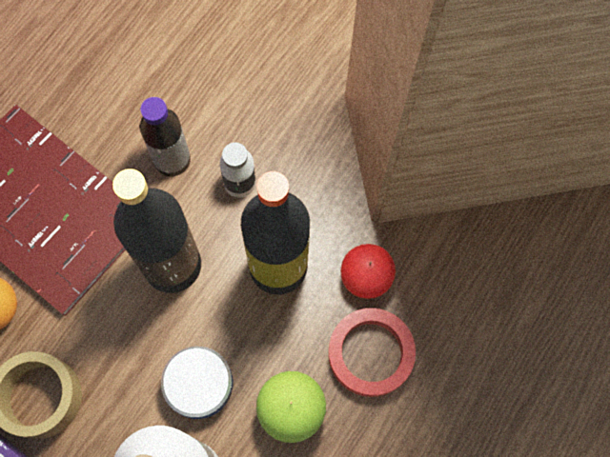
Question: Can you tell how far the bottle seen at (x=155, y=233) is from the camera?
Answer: 88.6cm

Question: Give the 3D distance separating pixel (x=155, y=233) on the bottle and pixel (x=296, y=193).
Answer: 28.6cm

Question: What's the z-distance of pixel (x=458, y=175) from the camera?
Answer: 99cm

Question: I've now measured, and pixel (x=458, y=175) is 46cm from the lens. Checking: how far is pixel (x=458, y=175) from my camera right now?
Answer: 46cm

